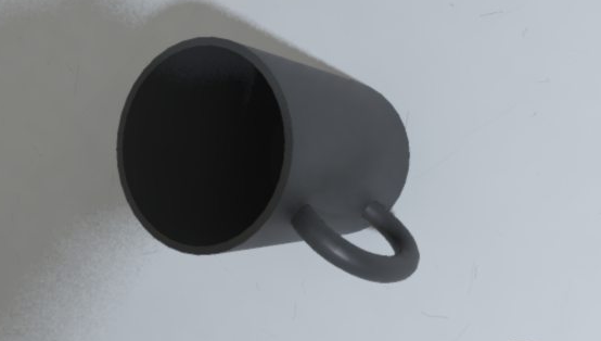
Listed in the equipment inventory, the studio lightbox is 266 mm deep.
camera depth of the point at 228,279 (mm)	364
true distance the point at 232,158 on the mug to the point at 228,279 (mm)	79
